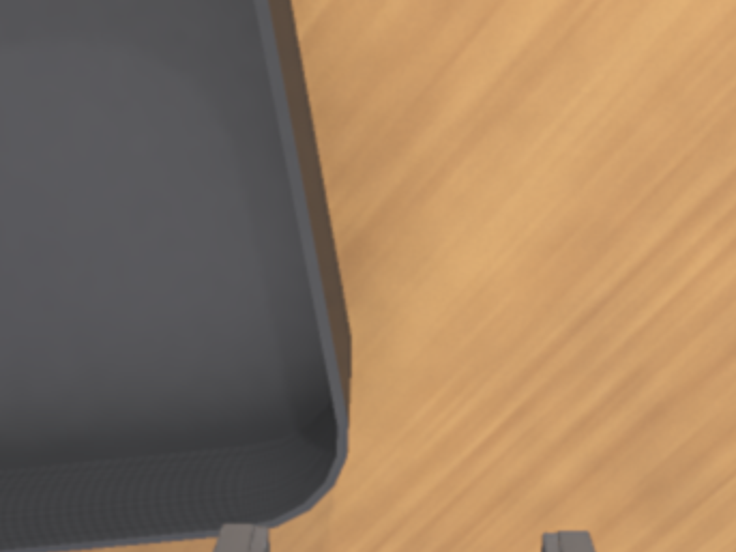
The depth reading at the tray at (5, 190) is 255 millimeters.
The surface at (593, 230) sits 262 millimeters from the camera.
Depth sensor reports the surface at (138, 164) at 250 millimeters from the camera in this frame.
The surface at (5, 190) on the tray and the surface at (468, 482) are 142 millimeters apart.
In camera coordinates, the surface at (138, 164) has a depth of 250 millimeters.
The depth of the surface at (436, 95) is 243 millimeters.
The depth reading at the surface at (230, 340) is 277 millimeters.
